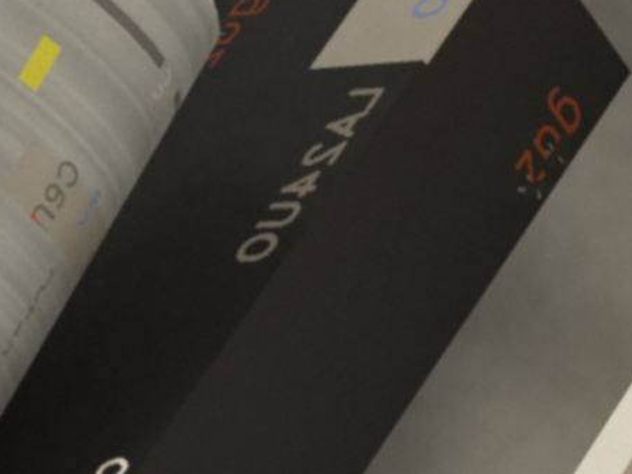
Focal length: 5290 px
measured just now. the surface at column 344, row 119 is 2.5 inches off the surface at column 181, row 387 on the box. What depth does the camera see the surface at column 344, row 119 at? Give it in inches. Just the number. 35.6
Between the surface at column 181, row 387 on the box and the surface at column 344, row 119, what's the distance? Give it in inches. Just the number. 2.5
